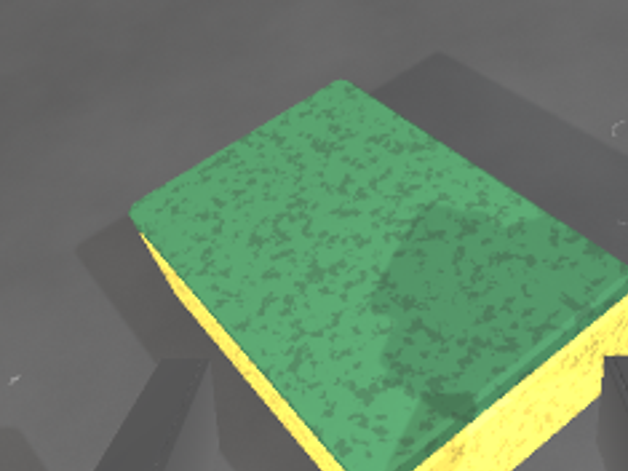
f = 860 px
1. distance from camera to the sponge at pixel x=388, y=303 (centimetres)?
16.7cm.
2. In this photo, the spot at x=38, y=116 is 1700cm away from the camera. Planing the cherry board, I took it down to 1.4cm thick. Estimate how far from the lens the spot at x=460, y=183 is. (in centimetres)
18.5cm.
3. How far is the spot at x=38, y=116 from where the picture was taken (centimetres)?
It looks closer to 31.1cm, so I'd double-check that 1700cm.
